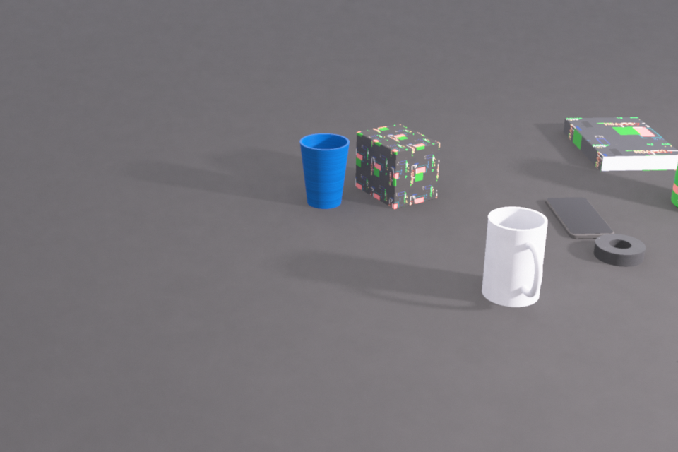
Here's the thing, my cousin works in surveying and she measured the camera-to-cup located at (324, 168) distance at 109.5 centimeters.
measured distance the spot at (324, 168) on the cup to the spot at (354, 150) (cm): 22
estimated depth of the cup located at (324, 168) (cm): 109.5
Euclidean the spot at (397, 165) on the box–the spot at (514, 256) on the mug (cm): 25.1
